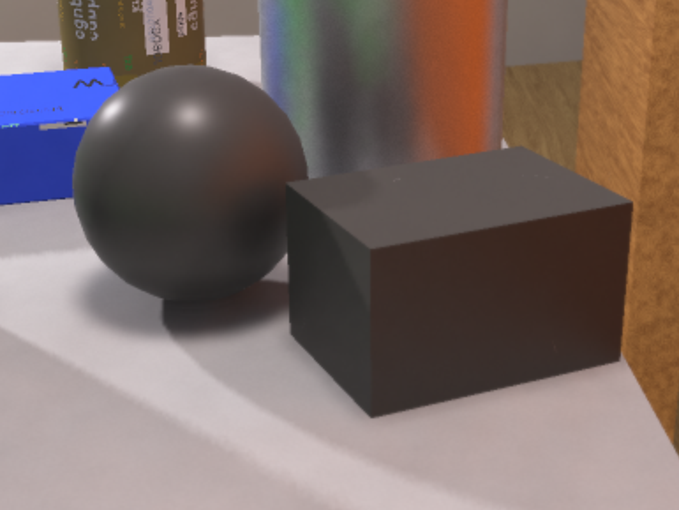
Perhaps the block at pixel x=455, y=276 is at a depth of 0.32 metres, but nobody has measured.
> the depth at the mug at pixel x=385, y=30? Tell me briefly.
0.387 metres, roughly.
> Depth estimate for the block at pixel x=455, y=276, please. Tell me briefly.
0.299 metres from the camera.
